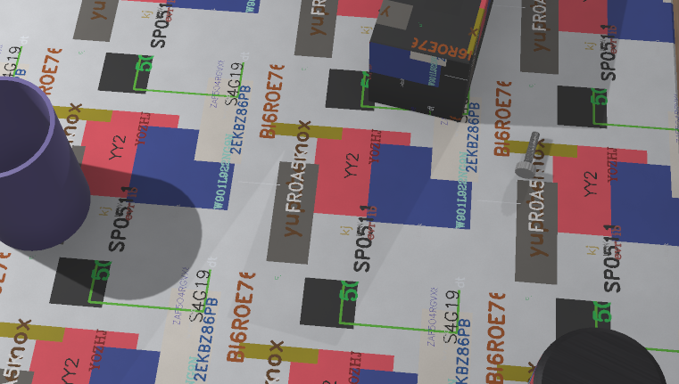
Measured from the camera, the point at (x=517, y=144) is 31.9 inches away.
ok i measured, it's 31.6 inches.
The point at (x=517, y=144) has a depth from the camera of 31.6 inches.
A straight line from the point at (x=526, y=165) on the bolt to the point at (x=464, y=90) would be 2.7 inches long.
